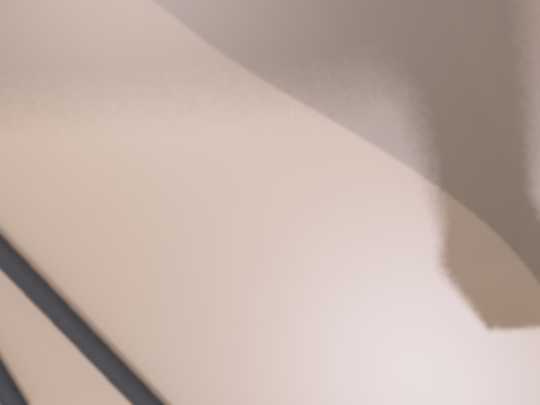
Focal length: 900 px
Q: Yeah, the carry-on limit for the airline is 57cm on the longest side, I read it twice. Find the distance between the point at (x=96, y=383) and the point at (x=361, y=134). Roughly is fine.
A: about 5cm
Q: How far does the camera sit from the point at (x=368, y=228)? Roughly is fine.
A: about 11cm
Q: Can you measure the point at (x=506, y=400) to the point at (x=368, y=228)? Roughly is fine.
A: about 3cm
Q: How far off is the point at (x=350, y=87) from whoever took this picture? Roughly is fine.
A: about 11cm
